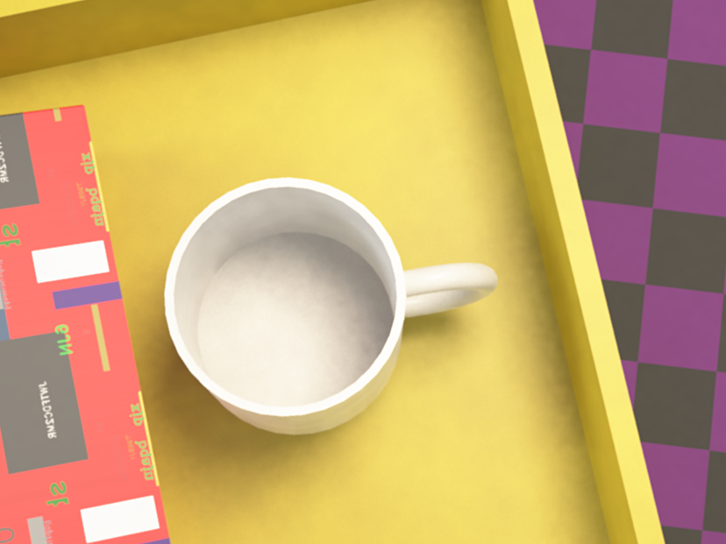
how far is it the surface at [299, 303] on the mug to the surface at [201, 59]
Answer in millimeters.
approximately 113 mm
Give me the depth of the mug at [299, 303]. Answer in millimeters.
approximately 702 mm
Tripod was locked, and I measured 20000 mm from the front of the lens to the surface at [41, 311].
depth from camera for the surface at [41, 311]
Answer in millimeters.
That 20000 mm doesn't fit this picture. I'd estimate 631 mm.
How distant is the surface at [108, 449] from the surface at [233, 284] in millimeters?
approximately 106 mm
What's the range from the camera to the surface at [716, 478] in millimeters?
approximately 696 mm
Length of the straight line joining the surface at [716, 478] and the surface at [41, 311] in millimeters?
approximately 278 mm
